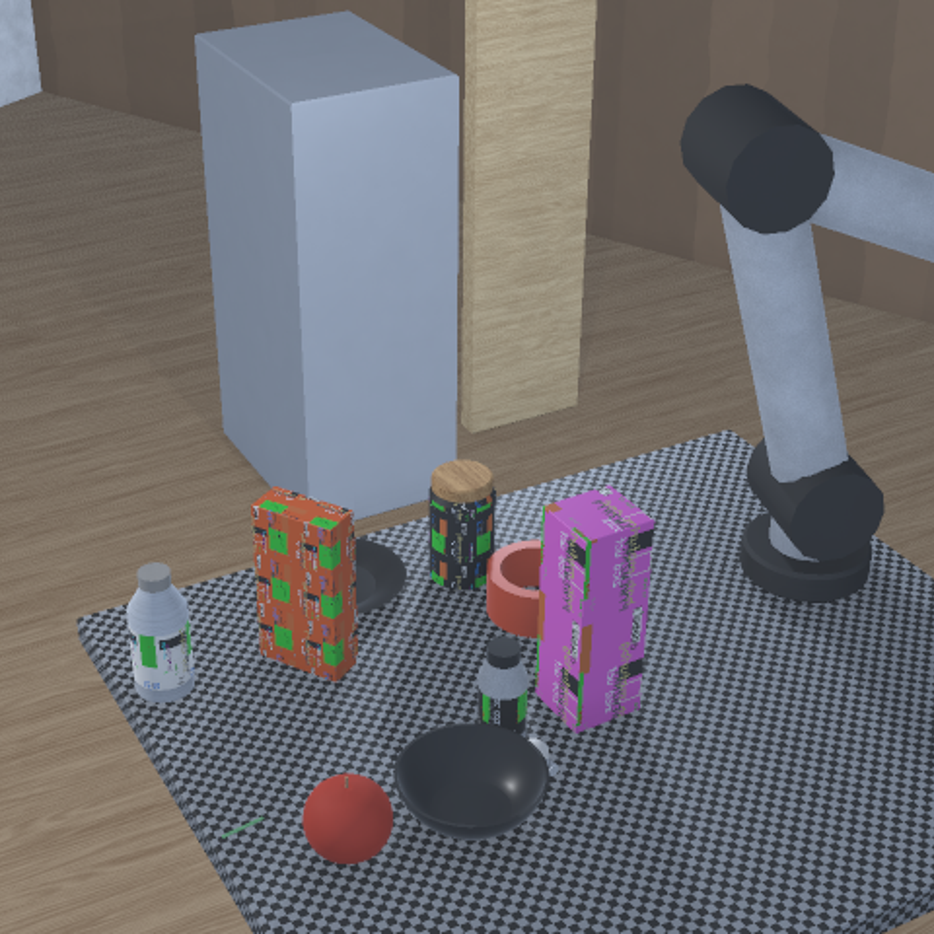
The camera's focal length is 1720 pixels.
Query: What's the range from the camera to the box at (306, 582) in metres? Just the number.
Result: 1.59
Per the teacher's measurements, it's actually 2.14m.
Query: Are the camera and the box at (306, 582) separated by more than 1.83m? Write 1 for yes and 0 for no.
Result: 1
